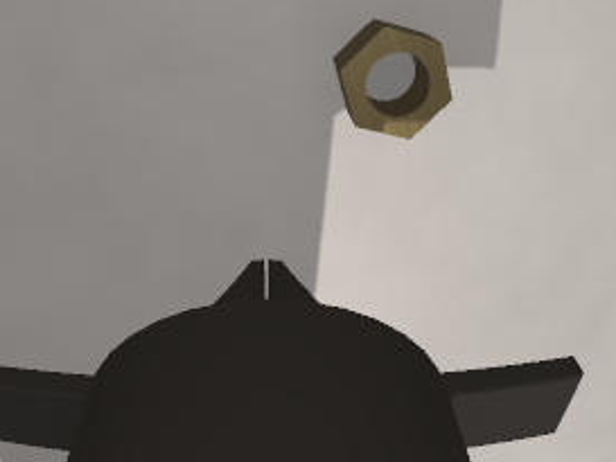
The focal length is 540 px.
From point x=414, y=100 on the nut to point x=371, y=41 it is 0.022 m.
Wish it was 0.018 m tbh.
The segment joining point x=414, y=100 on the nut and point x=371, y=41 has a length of 0.022 m.
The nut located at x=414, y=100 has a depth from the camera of 0.133 m.
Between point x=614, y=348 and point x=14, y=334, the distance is 0.24 m.
